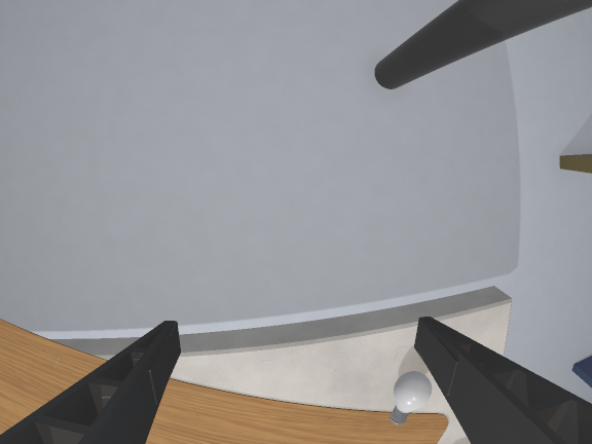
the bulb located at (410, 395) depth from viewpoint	7.6 inches
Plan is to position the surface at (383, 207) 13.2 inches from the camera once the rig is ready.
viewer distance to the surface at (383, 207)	38.6 inches
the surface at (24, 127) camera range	33.9 inches
